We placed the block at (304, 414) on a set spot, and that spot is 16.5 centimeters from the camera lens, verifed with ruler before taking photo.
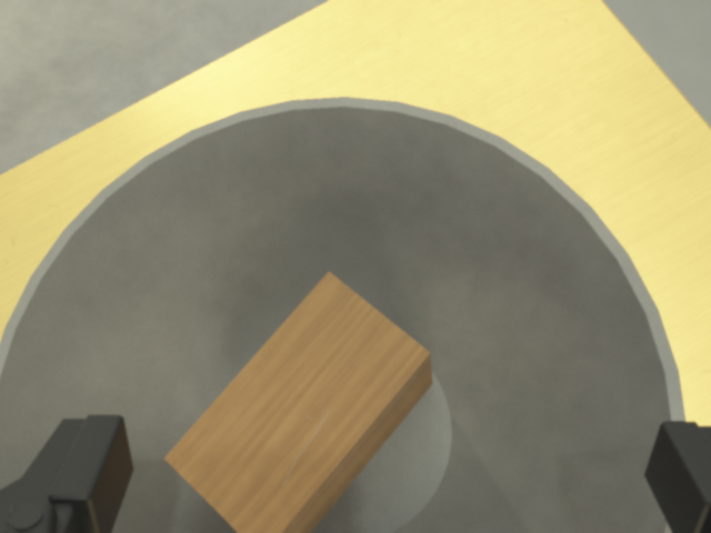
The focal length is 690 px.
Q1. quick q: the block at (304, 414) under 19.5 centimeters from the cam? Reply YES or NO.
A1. YES

